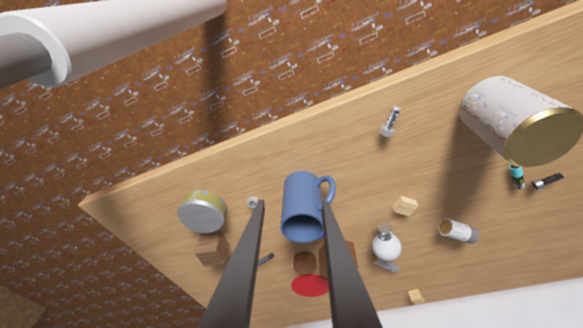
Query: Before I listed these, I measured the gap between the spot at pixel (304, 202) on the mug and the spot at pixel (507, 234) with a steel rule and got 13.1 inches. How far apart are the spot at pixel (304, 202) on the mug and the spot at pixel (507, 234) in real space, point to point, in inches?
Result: 13.1 inches
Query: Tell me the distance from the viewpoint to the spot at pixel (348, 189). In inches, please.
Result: Approx. 13.7 inches
